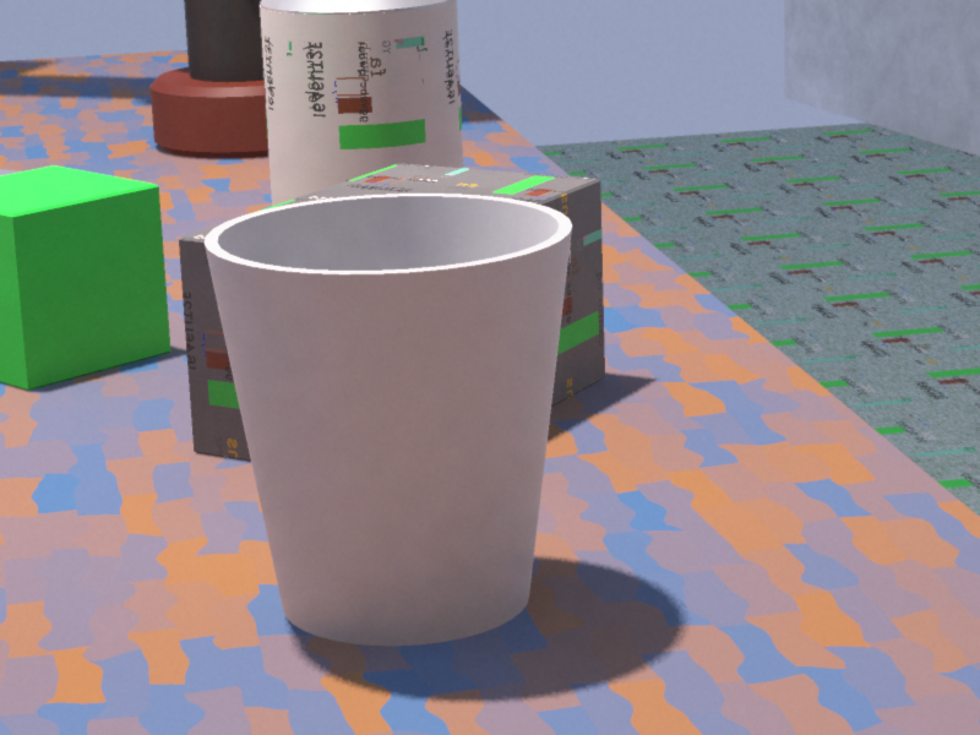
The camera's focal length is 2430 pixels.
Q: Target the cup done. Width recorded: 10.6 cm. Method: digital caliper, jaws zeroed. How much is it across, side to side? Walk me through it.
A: Actual span ~ 10.6 cm, as given
There's nothing to calculate: the width is 10.6 cm.
